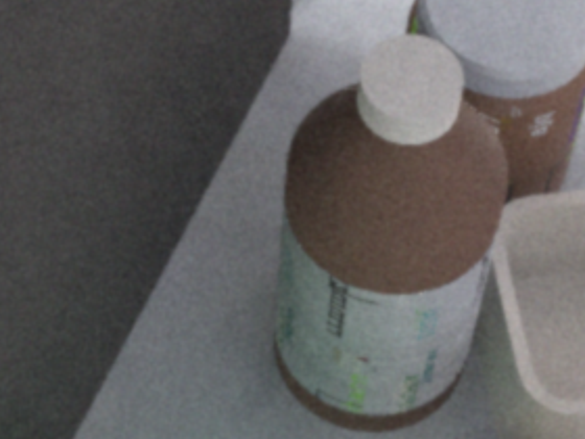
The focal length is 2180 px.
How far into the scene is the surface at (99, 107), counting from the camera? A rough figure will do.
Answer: Somewhere near 63cm.
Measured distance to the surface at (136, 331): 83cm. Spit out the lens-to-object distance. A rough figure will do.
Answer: According to the information above, 83cm.
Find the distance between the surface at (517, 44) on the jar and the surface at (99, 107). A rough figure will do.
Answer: Straight line: 17cm.
